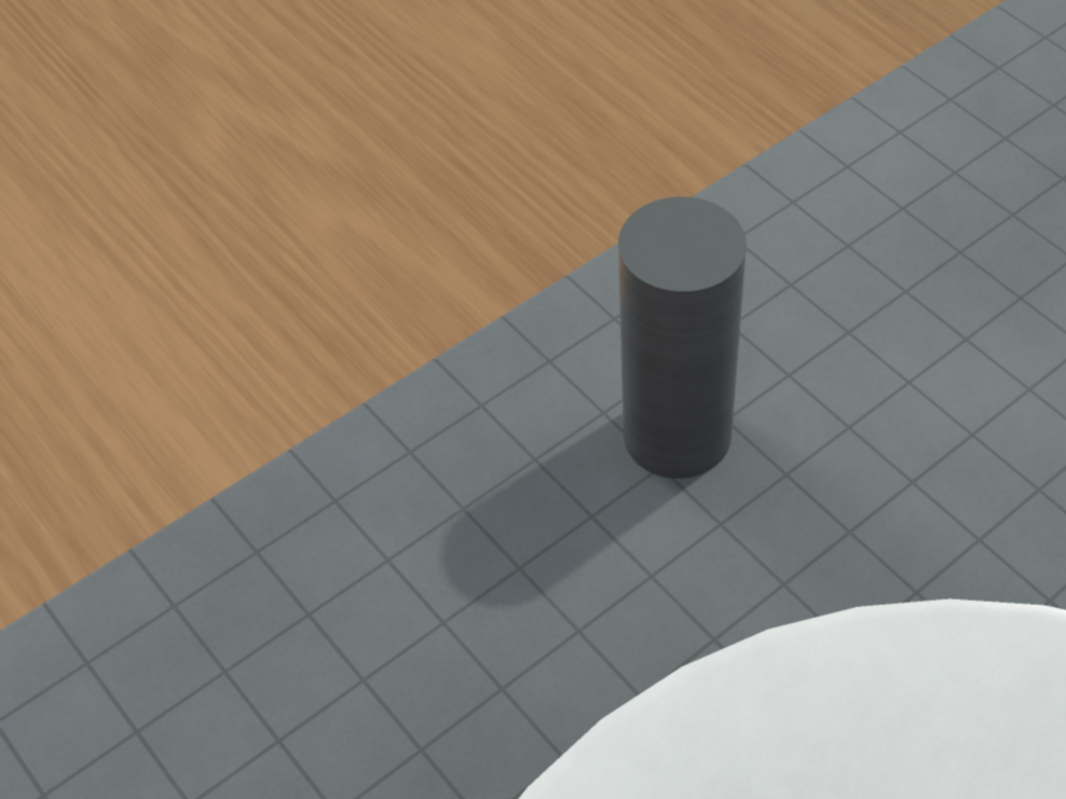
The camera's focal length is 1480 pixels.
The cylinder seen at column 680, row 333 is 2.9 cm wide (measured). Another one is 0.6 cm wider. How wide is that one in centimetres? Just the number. 3.5
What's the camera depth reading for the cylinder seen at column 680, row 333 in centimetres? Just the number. 35.4
